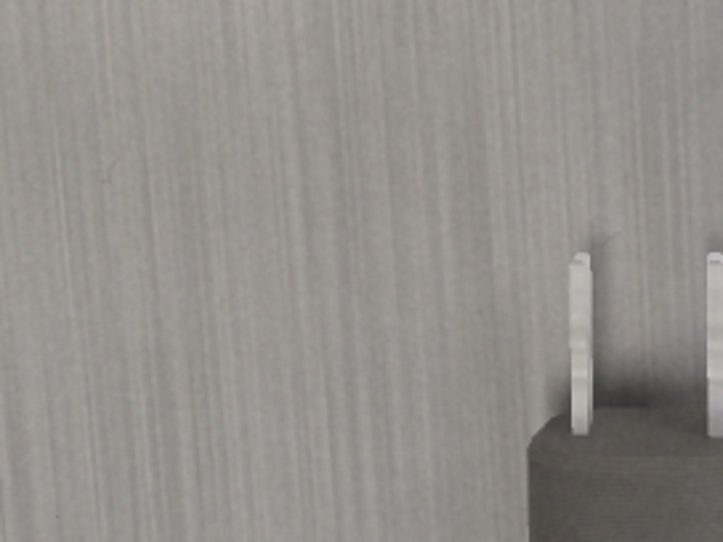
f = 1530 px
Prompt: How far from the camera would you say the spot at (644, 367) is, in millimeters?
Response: 158 mm

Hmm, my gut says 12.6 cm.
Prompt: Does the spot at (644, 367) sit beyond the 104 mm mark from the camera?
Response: yes

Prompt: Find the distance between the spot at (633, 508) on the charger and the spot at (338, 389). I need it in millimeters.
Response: 40 mm

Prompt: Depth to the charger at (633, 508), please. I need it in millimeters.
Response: 137 mm

